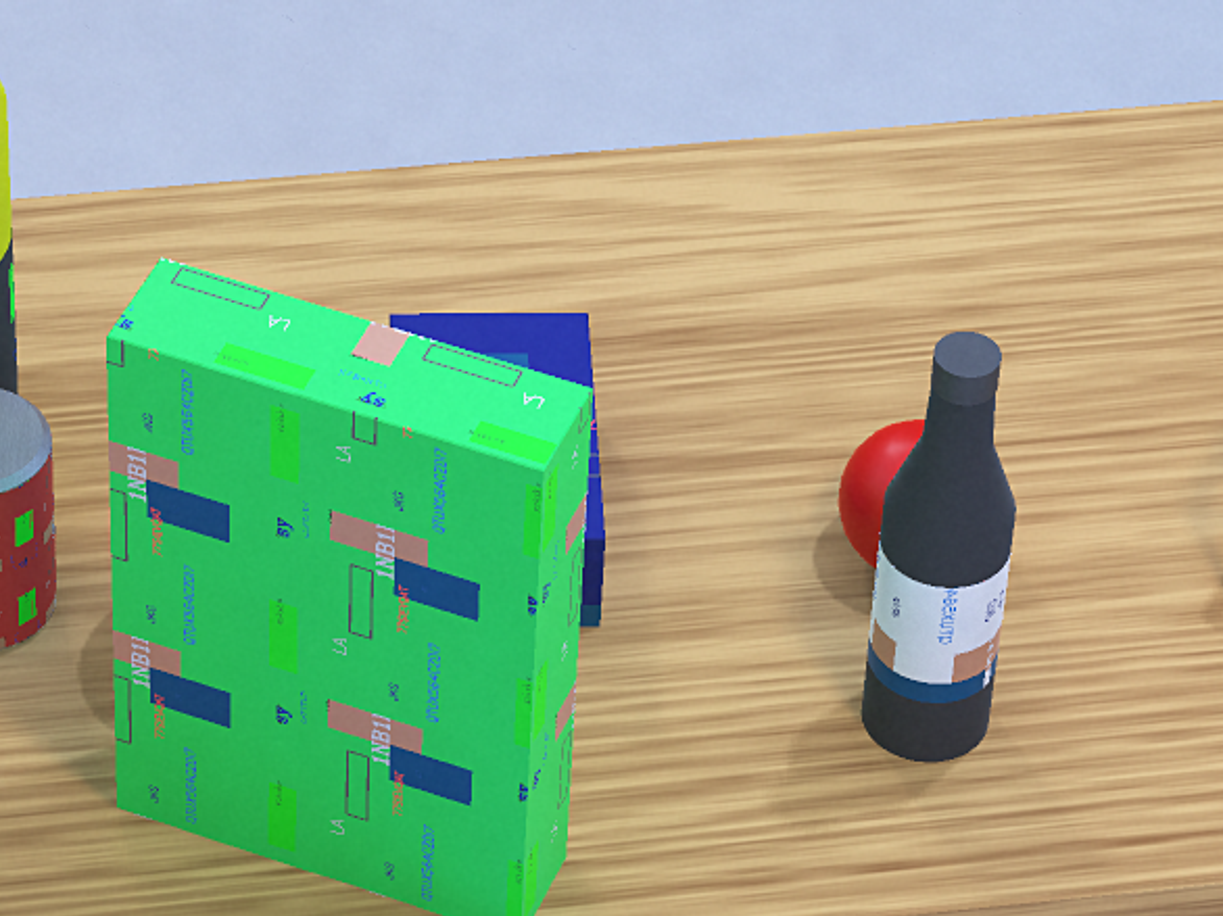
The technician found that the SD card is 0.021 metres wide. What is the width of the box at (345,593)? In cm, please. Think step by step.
Distance ≈ 259.5 cm
Edge pixels: (114, 585), (578, 612)
Size in pixels = √((578 - 114)² + (612 - 585)²) = 465 px
Focal length ≈ 5940 px
Real size = distance · size in pixels / focal length = 259.5 · 465 / 5940 = 20.3 cm
